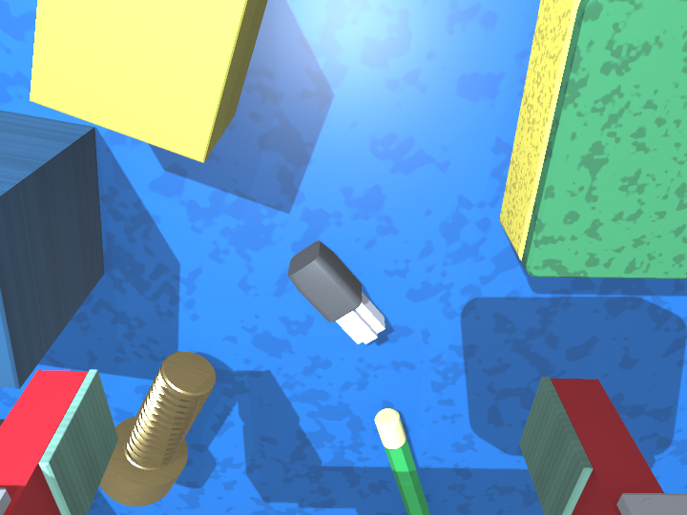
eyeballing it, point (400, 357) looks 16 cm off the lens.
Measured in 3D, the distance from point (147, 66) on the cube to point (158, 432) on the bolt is 12.9 cm.
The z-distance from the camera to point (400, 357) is 19.7 cm.
